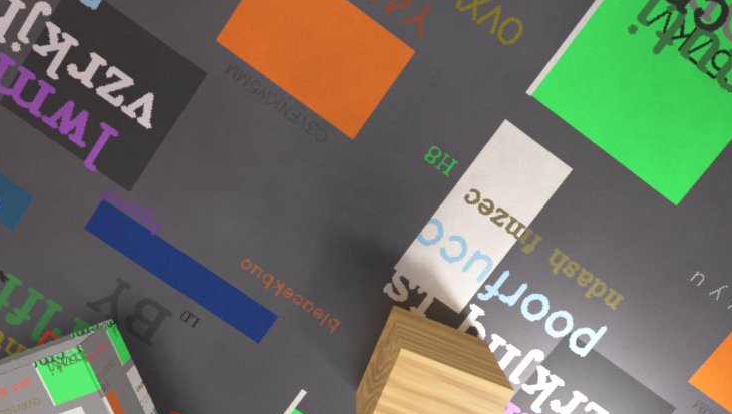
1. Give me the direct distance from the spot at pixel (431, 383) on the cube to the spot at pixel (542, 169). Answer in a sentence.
I get 9 cm.
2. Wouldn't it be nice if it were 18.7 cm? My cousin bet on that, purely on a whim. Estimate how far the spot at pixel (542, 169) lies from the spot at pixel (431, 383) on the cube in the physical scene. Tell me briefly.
Just about 9 cm.
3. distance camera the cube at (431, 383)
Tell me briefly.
Roughly 17.5 cm from the viewpoint.
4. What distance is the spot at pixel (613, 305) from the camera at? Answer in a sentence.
I'd estimate 21.3 cm.
